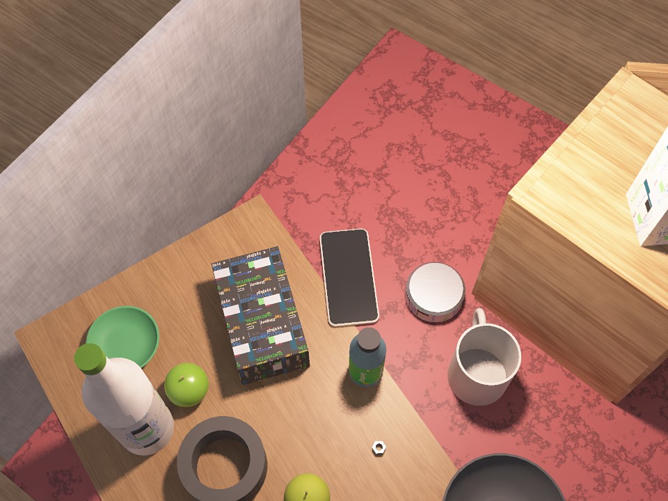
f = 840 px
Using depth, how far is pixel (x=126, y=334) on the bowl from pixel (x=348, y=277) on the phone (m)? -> 0.332m.
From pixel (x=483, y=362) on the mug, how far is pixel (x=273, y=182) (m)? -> 0.428m.
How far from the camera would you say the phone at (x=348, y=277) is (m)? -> 1.247m.
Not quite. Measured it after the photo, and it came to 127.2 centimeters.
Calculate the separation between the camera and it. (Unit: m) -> 1.272m.
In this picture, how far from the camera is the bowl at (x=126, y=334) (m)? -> 1.238m.
